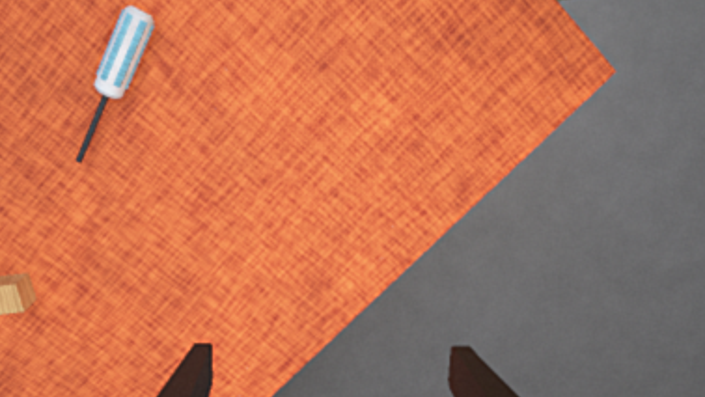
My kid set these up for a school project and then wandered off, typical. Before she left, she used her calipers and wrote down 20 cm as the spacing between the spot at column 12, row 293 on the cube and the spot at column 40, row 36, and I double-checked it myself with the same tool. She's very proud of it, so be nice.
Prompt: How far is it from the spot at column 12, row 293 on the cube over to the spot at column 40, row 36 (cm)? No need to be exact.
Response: 20

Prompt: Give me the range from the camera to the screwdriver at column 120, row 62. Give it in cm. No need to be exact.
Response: 38

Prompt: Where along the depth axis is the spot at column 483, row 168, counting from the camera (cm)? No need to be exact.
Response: 45

